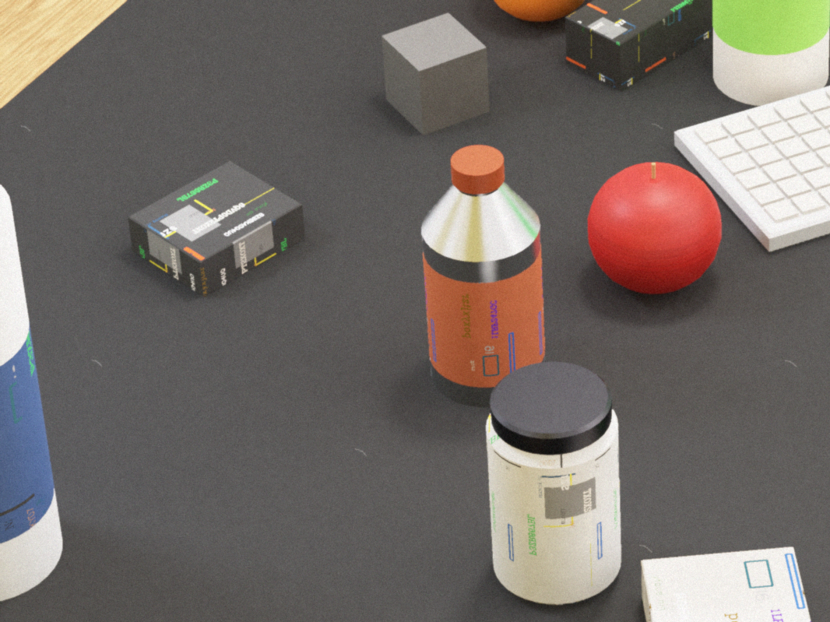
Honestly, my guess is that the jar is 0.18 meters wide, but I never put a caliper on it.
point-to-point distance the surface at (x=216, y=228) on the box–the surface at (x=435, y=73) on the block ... 0.19 meters.
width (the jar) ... 0.07 meters.
